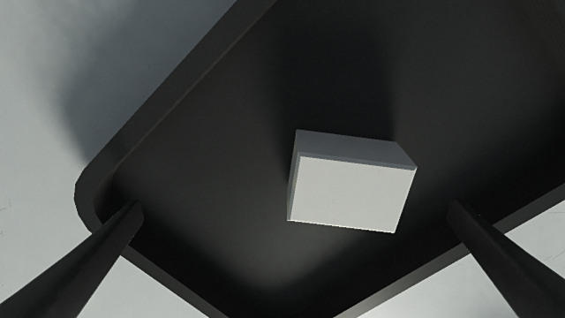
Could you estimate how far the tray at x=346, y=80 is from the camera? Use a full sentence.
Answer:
The camera is separated from the tray at x=346, y=80 by 4.3 inches.
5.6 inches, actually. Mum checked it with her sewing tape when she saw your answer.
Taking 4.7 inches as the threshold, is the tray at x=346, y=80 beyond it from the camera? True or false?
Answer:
true
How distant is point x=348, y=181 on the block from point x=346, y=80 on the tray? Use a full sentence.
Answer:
Between point x=346, y=80 on the tray and point x=348, y=181 on the block, the distance is 1.9 inches.
